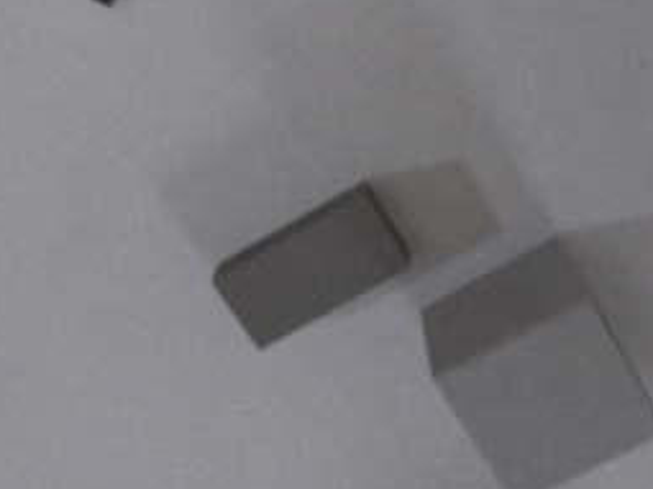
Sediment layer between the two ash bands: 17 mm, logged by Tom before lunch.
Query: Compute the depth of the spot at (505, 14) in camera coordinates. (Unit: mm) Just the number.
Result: 226
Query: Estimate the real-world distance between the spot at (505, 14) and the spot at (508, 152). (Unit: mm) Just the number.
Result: 32
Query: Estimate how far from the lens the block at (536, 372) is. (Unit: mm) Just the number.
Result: 214
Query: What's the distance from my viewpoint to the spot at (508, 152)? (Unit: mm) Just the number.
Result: 237
